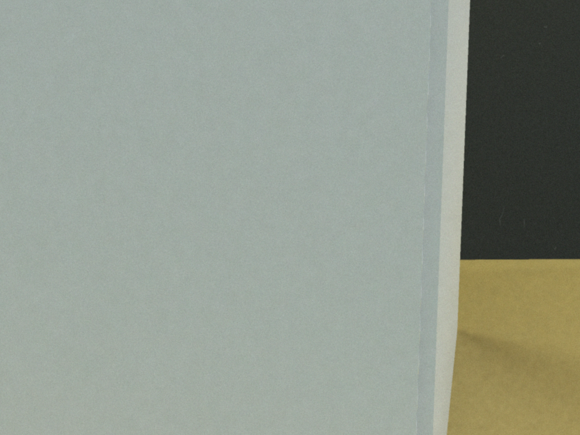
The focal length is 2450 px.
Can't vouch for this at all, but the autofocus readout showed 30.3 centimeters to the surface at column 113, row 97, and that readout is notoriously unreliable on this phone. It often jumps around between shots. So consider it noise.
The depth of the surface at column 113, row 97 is 69.1 centimeters.
